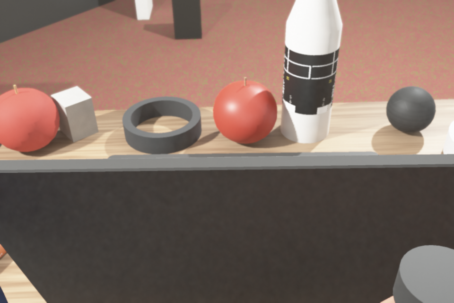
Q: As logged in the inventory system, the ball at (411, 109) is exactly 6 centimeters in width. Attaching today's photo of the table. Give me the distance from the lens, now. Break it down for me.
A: True size ≈ 6.0 cm (given)
Edges: (386, 109), (435, 109)
Size in pixels = 435 - 386 = 49 px
Focal length ≈ 480 px
Depth = focal length × true size / size in pixels = 480 × 6.0 / 49 = 58.8 cm
